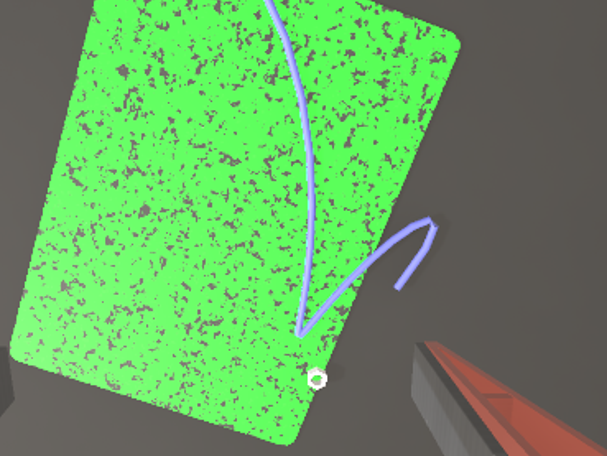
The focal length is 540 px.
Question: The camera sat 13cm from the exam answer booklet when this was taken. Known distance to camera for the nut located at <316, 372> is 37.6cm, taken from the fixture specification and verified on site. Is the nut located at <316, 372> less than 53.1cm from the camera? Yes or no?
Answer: yes

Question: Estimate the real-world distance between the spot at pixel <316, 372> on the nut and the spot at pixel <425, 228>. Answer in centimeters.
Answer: 12.5

